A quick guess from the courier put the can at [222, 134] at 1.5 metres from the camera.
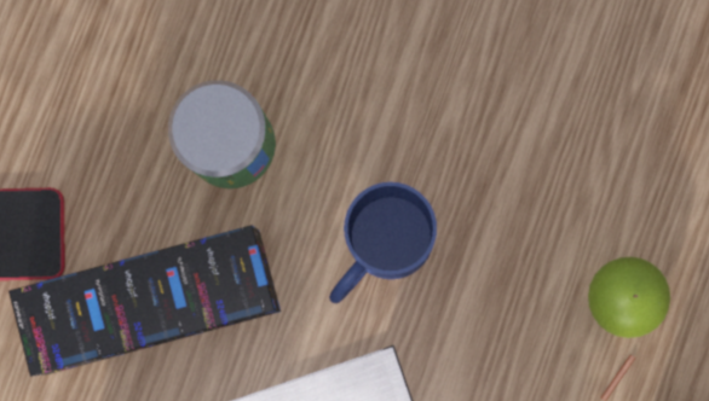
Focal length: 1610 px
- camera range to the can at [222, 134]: 1.2 metres
